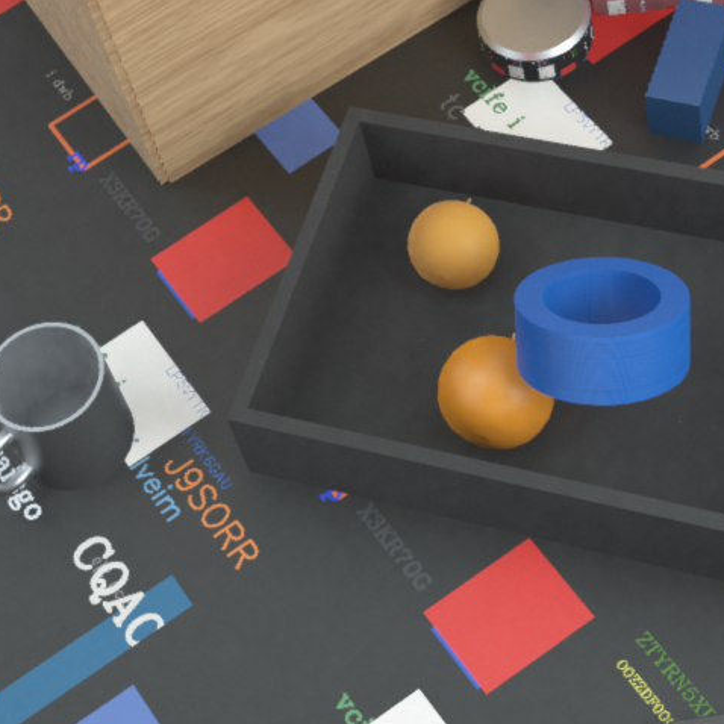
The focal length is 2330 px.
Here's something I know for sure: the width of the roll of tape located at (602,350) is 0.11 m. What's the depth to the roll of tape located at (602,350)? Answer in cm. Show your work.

Physical span = 11.0 cm (given)
Opposite edges: (515, 331), (688, 331)
Span in the image = 688 - 515 = 173 px
Distance = focal length * physical span / span in the image = 2330 * 11.0 / 173 = 148.2 cm
